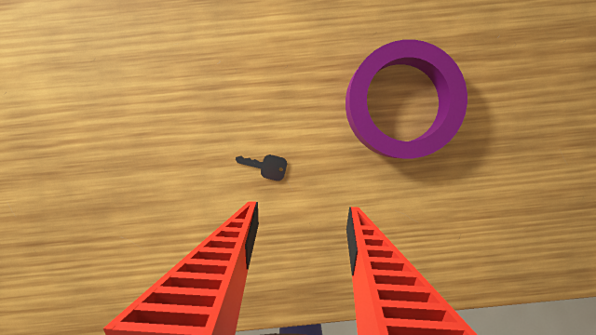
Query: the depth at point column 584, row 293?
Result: 328 millimetres
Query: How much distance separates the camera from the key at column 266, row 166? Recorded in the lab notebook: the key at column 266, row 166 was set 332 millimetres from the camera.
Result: 332 millimetres
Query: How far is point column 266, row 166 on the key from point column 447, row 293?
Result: 232 millimetres
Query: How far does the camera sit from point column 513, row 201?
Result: 339 millimetres
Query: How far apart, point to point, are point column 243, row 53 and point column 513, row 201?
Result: 318 millimetres
